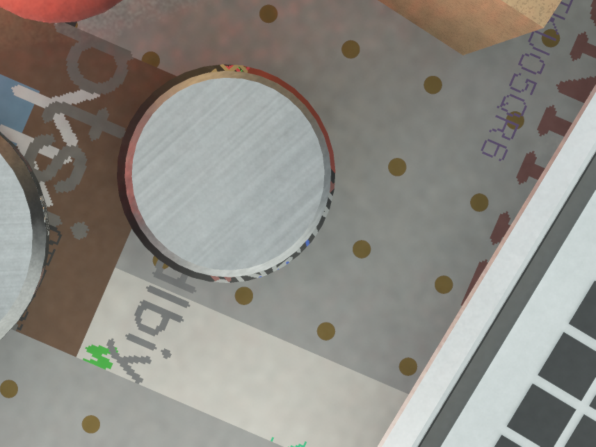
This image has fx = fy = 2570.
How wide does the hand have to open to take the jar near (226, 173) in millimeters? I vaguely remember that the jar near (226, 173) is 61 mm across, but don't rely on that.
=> Approx. 64 mm
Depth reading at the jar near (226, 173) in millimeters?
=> Approx. 722 mm
